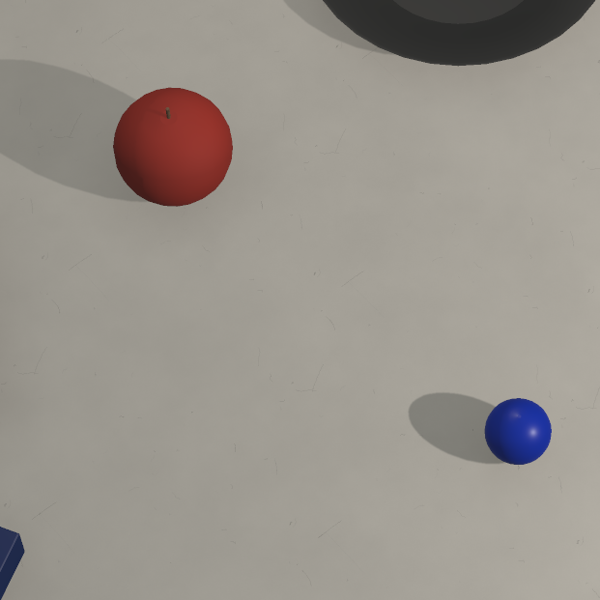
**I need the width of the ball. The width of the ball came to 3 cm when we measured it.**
3 cm wide.

